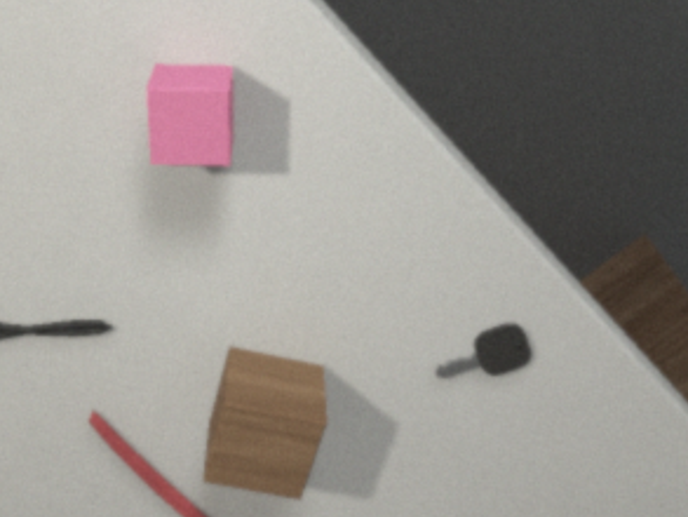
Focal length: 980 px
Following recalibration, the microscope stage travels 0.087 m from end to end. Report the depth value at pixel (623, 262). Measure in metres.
1.288 m
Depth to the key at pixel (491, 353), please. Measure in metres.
0.46 m
